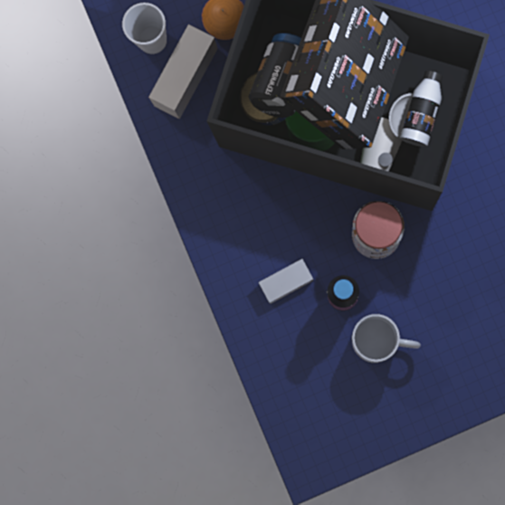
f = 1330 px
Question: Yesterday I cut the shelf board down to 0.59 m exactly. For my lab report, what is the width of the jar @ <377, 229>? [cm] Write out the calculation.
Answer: Distance from the camera: about 211.1 cm
Edge pixels: (352, 229), (403, 229)
Apparent span = 403 - 352 = 51 px
Real span = distance from the camera * apparent span / focal length = 211.1 * 51 / 1330 = 8.1 cm
